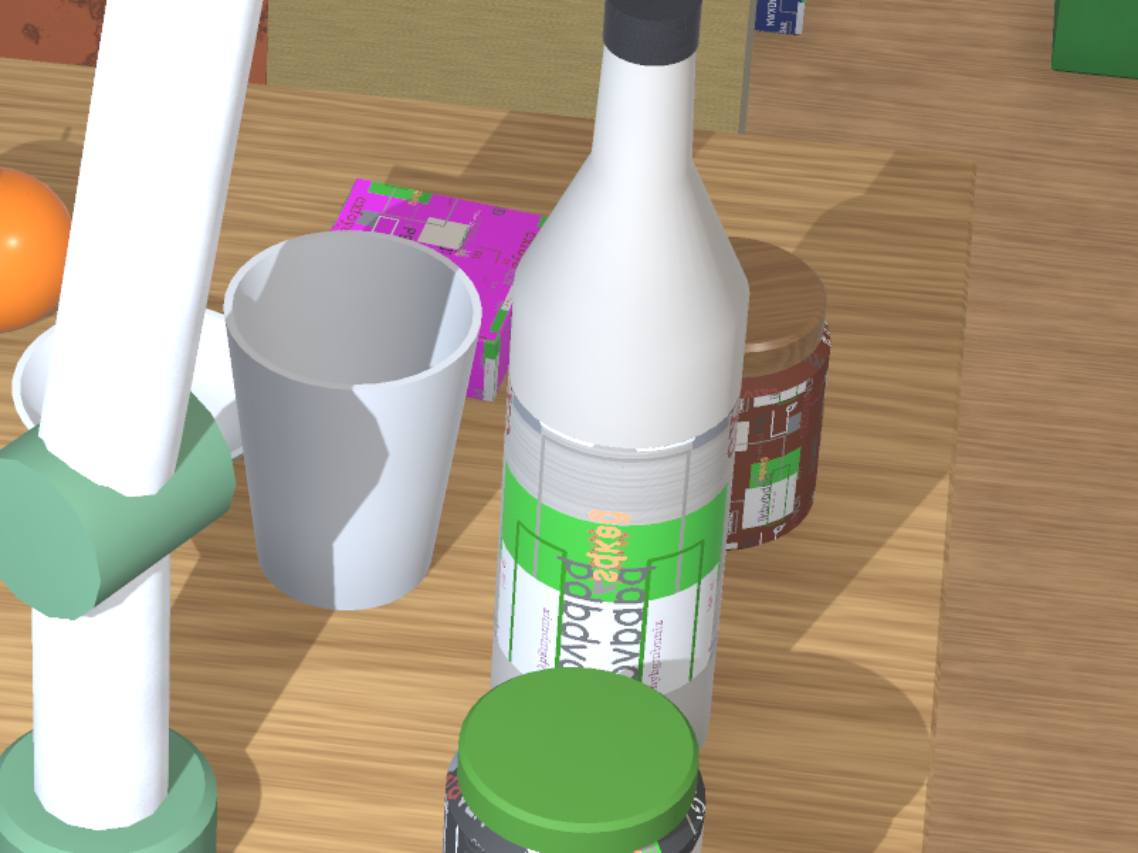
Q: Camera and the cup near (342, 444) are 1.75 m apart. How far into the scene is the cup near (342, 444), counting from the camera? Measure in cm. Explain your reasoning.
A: Depth: about 175.0 cm (given)
There's nothing to calculate: the depth is 175.0 cm.
